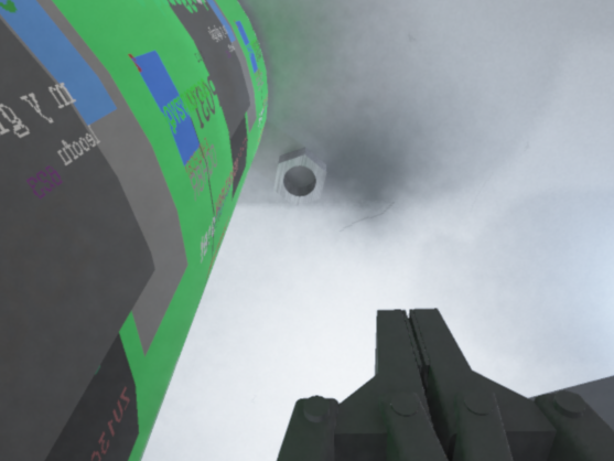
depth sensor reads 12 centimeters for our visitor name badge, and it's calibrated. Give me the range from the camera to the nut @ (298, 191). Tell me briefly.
Somewhere near 12 centimeters.
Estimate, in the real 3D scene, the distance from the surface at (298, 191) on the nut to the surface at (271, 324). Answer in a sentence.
My estimate is 5 centimeters.
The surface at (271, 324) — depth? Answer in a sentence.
The surface at (271, 324) sits about 15 centimeters away.
